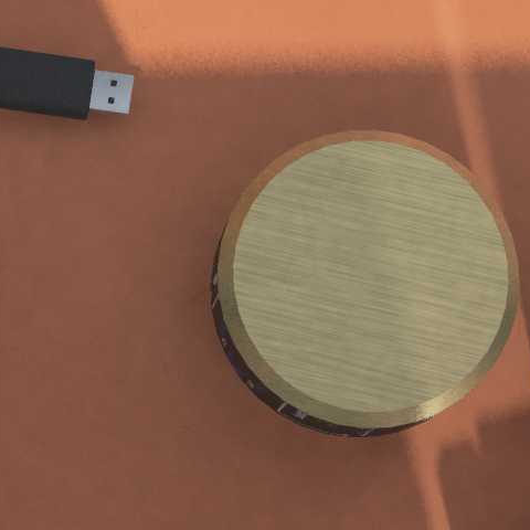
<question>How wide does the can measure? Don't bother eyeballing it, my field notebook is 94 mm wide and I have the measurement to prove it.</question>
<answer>87 mm</answer>
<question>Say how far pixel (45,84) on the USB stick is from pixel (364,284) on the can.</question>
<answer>112 mm</answer>
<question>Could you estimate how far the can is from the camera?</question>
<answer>622 mm</answer>
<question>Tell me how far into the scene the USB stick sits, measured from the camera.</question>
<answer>657 mm</answer>
